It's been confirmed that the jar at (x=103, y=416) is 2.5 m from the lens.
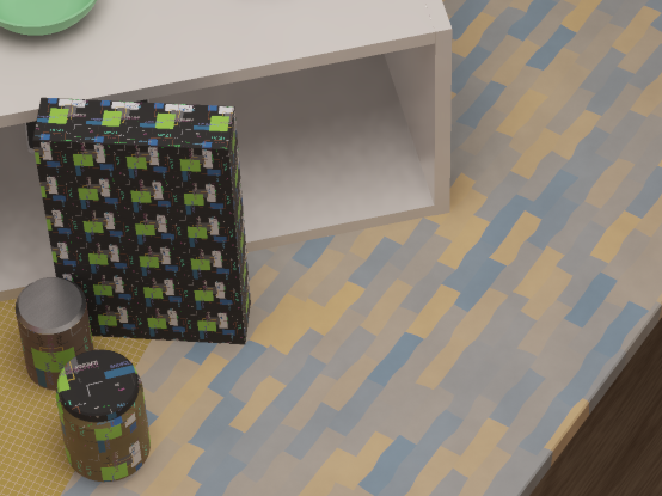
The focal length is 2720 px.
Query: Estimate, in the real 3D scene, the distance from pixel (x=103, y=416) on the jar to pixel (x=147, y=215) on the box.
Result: approx. 0.2 m
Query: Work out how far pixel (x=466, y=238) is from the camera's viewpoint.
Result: approx. 2.8 m
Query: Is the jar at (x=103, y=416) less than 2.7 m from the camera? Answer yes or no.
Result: yes
